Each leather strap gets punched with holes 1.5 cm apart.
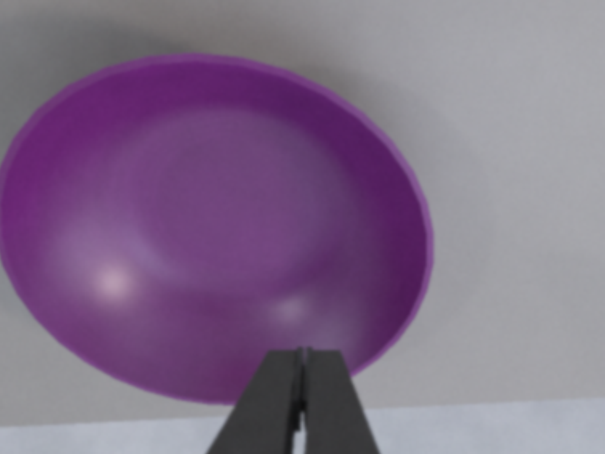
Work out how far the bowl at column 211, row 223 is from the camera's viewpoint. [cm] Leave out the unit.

29.3

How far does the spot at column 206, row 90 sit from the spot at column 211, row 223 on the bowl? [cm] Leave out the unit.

7.6

